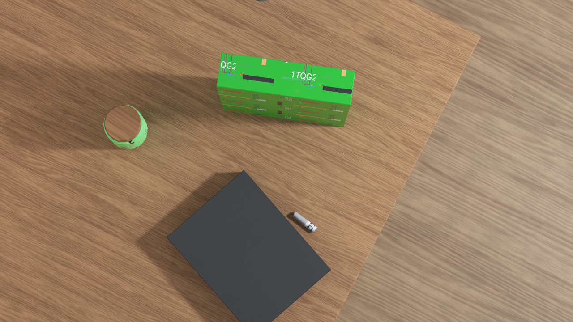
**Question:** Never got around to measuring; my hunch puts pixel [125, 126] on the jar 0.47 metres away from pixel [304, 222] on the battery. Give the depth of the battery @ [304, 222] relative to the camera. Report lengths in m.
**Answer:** 2.86 metres.

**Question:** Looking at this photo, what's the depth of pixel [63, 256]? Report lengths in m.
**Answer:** 2.86 metres.

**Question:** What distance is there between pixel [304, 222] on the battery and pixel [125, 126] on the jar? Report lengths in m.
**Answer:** 0.34 metres.

